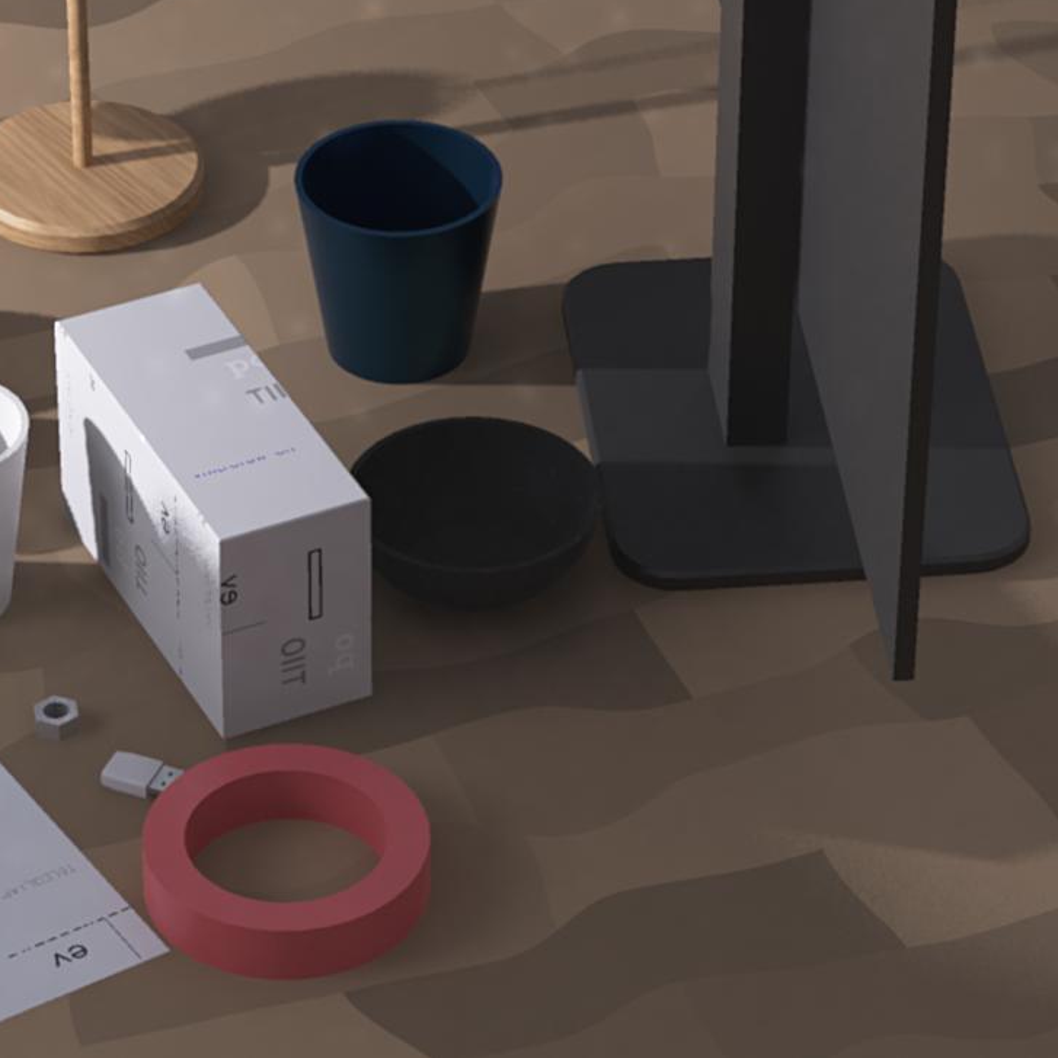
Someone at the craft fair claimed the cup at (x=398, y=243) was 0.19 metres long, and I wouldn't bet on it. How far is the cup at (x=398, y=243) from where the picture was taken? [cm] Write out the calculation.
True size ≈ 11.0 cm
Edge pixels: (387, 121), (438, 378)
Size in the image = √((438 - 387)² + (378 - 121)²) = 262 px
Focal length ≈ 5880 px
Depth = focal length · true size / size in the image = 5880 · 11.0 / 262 = 246.9 cm
